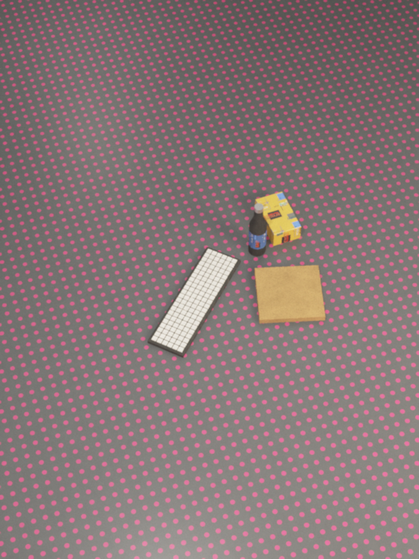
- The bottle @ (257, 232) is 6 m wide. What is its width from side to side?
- I think there's been a mix-up: it looks like 6 cm, not 6 m.
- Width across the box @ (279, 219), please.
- ~10 cm
